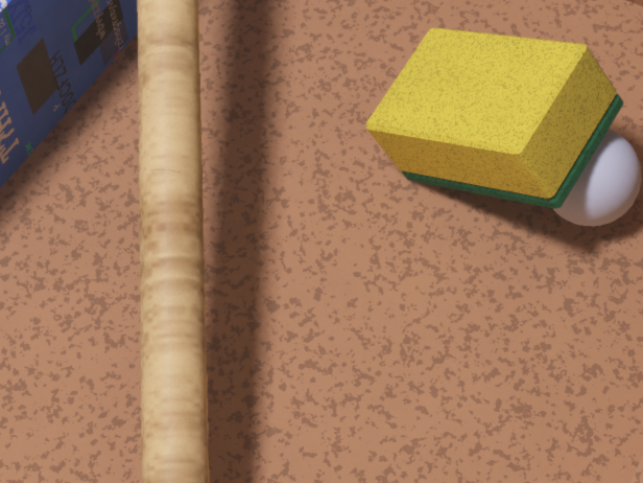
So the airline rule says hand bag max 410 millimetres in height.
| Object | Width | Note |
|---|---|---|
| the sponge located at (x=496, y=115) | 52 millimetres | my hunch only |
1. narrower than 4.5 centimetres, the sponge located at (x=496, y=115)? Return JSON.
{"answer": false}
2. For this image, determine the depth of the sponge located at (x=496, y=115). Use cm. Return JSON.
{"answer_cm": 73}
